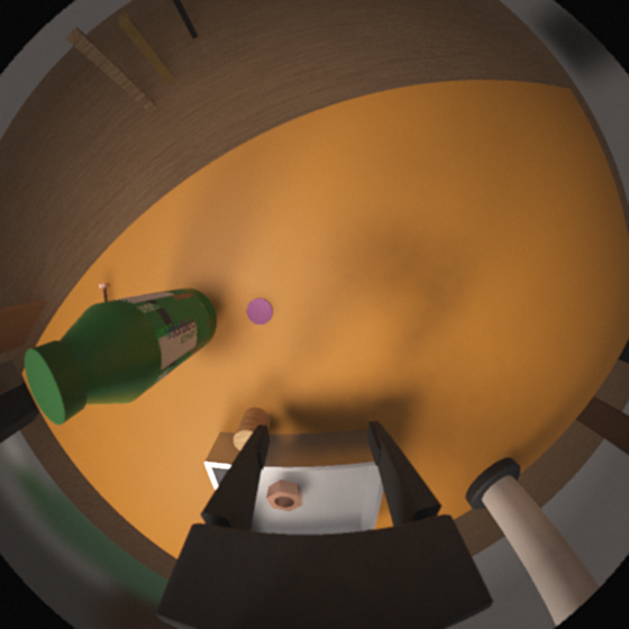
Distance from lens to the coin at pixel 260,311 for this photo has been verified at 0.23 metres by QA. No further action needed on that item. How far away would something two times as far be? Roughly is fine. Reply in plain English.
That would be 0.46 metres.
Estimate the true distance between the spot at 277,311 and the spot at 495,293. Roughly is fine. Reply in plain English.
0.25 metres
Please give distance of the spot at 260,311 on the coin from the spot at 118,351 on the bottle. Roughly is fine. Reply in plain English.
It comes to 0.14 metres.
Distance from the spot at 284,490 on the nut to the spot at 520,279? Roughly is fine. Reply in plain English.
0.4 metres
